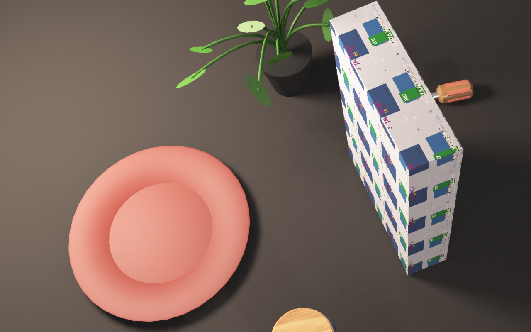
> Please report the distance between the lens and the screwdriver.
Approx. 97.3 centimeters.
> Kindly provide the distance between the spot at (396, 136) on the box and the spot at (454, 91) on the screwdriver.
Approx. 36.2 centimeters.
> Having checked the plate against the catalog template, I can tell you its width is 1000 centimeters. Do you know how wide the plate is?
It looks closer to 25.7 centimeters, so I'd double-check that 1000 centimeters.
